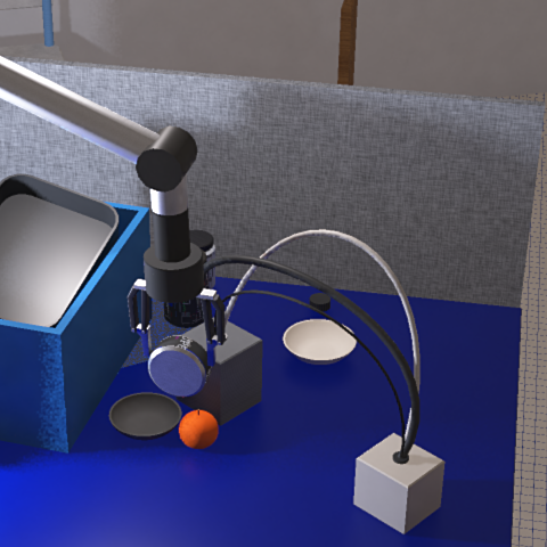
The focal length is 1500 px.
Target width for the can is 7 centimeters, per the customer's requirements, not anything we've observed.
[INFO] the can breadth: 8 centimeters.
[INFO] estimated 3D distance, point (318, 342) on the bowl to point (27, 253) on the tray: 52 centimeters.
